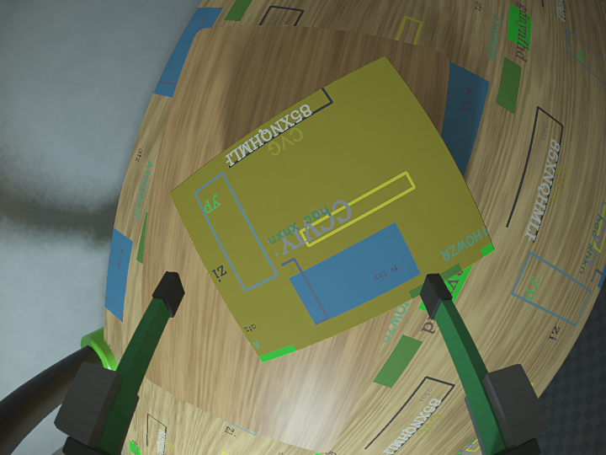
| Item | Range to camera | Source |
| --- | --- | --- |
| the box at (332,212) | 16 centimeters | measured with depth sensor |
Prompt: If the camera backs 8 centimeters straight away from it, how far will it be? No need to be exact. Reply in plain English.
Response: That comes to 24 centimeters.

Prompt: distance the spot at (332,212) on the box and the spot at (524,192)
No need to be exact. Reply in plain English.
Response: It comes to 22 centimeters.

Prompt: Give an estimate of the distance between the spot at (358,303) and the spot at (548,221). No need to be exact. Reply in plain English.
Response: It comes to 24 centimeters.

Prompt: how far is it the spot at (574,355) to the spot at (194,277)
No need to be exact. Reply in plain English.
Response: Straight line: 64 centimeters.

